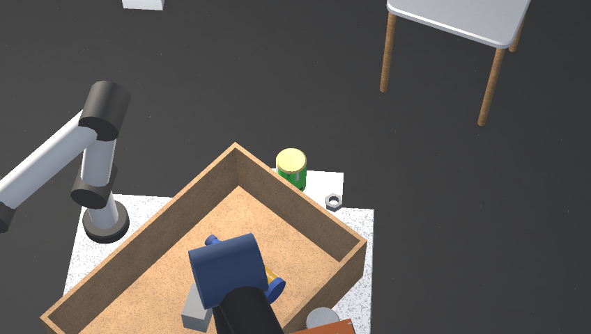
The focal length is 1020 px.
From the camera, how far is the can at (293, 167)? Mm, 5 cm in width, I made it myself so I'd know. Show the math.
True size ≈ 5.0 cm (from the question)
Opposite edges: (276, 170), (306, 170)
Apparent size = 306 - 276 = 30 px
Distance = focal length × true size / apparent size = 1020 × 5.0 / 30 = 170.0 cm
